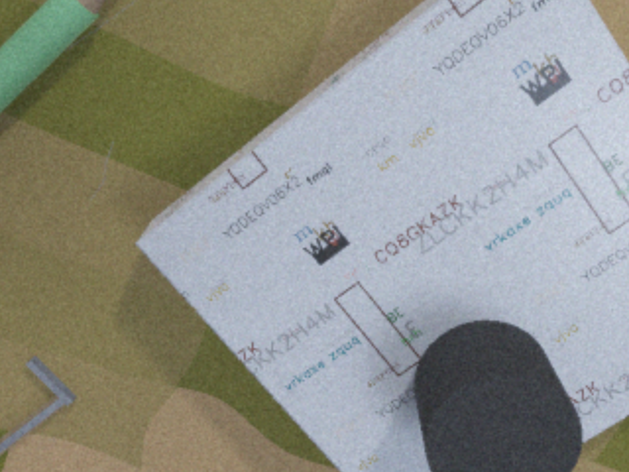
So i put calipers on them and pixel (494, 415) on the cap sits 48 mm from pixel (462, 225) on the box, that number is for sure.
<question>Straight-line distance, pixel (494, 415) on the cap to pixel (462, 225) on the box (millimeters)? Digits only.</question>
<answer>48</answer>
